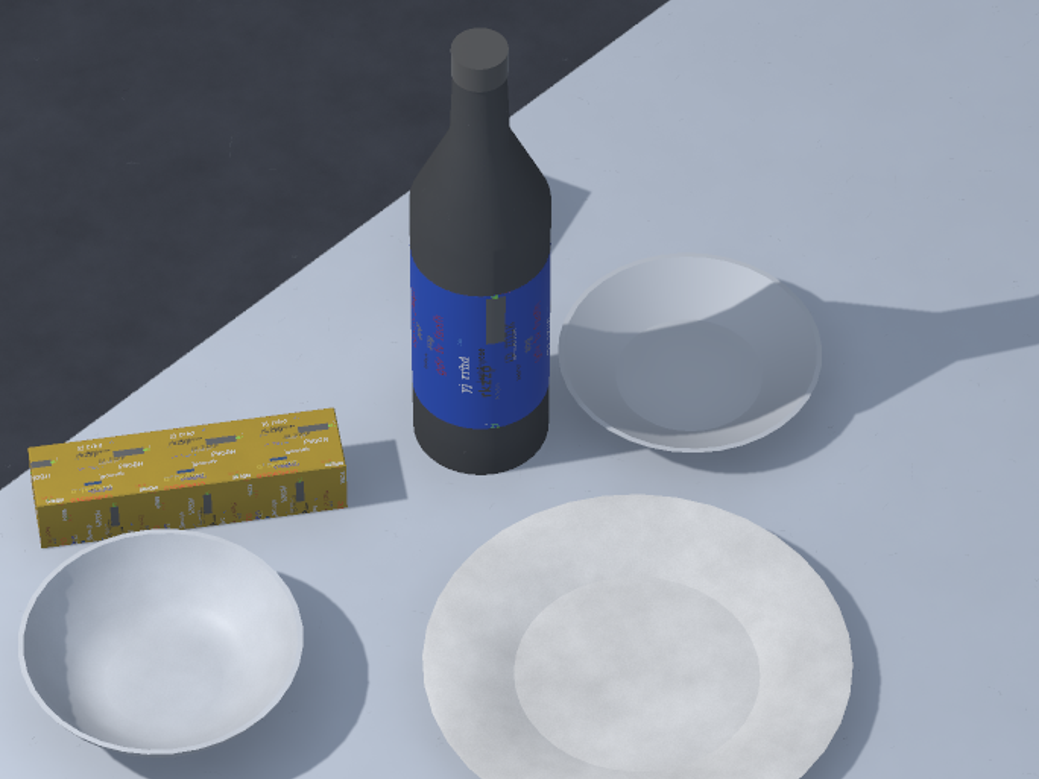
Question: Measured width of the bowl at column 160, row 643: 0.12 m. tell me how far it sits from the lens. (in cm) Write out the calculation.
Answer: Physical size ~ 12.0 cm (your figure)
Opposite edges: (18, 643), (303, 643)
Apparent size = 303 - 18 = 285 px
Focal length ~ 5630 px
Distance from the camera = focal length * physical size / apparent size = 5630 * 12.0 / 285 = 237.1 cm
